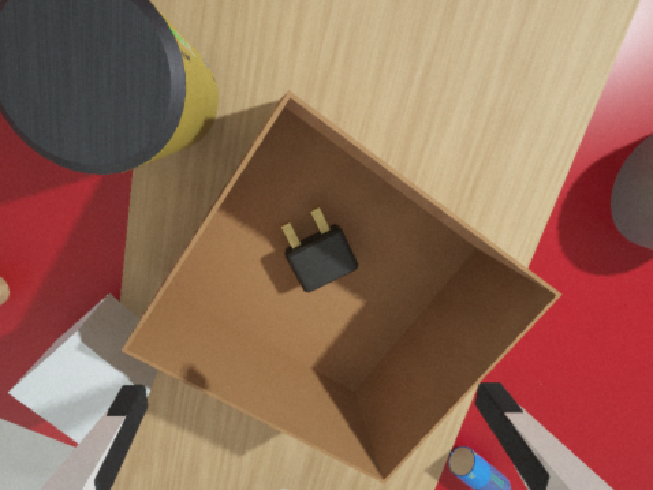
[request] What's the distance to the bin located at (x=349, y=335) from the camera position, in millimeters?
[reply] The camera is 308 mm from the bin located at (x=349, y=335).
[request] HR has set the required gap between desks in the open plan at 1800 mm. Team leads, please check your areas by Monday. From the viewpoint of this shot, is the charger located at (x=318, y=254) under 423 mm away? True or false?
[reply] True.
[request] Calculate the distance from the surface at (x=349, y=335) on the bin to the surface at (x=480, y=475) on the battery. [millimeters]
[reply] 169 mm
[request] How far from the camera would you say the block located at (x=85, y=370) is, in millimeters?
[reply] I'd say 224 mm.
